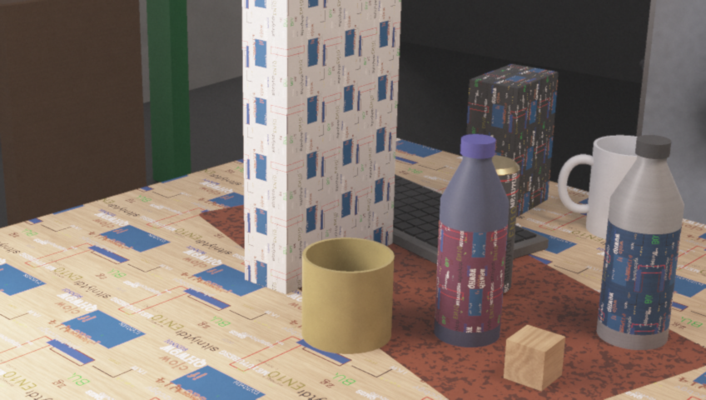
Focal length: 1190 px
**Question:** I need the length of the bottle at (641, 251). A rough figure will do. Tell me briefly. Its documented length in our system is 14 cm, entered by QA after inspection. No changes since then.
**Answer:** 14 cm, as you mentioned.

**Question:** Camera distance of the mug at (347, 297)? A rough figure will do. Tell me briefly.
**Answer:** 75 cm from the camera.

